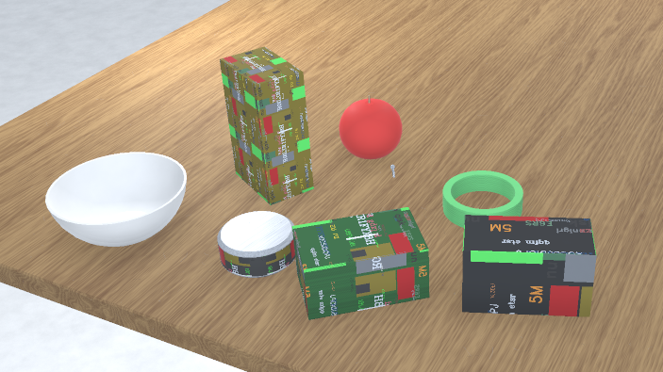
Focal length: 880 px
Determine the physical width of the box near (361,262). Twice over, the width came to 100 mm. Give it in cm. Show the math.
Actual size ≈ 10.0 cm (from the question)
No estimate is needed, so the answer is 10.0 cm.
